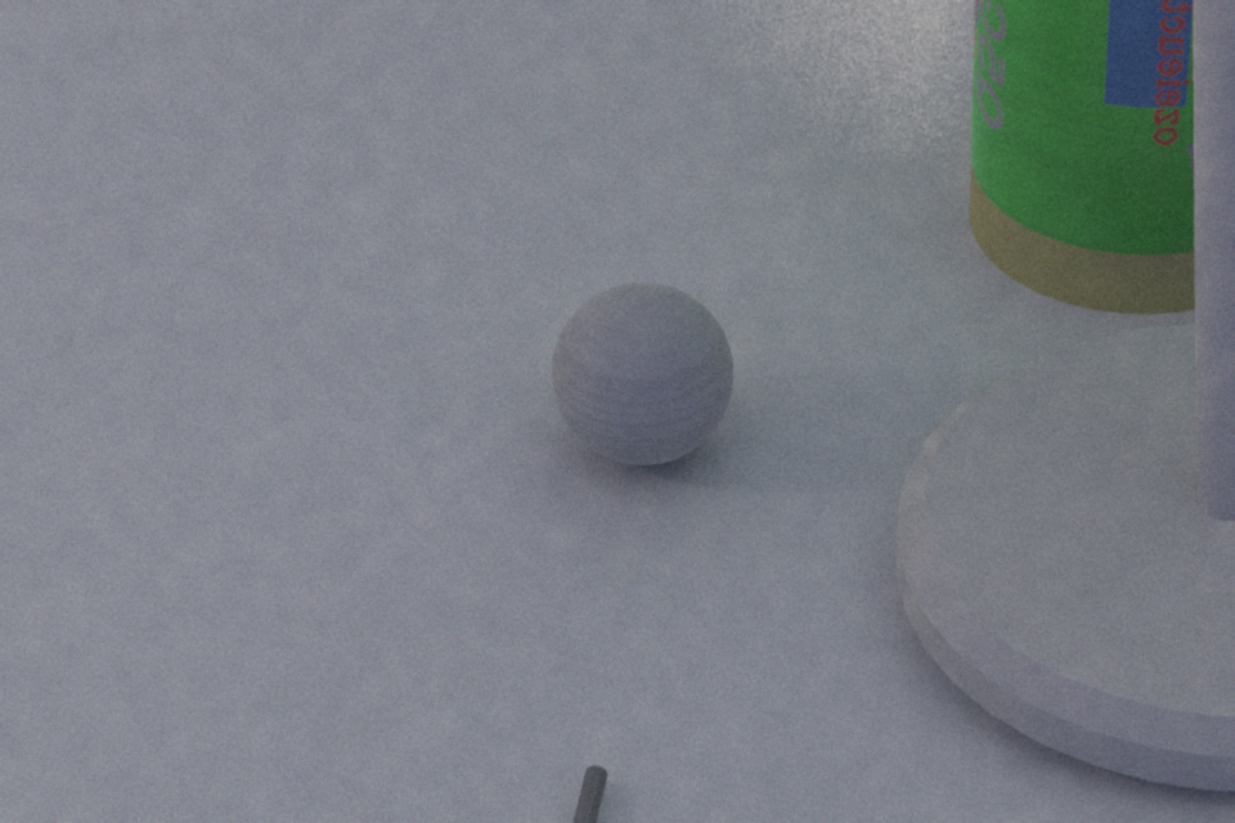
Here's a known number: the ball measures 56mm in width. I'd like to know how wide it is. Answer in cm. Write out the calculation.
Actual size ≈ 5.6 cm, as given
There's nothing to calculate: the width is 5.6 cm.
